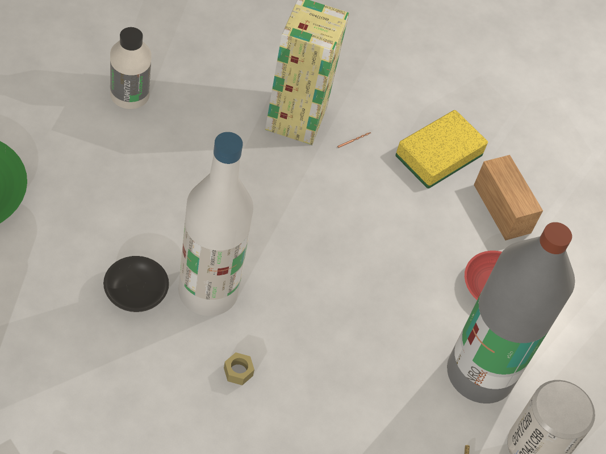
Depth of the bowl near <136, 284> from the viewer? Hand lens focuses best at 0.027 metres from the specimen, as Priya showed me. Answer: 1.5 metres
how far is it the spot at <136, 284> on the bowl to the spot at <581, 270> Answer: 0.6 metres
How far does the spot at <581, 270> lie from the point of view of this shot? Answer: 1.61 metres
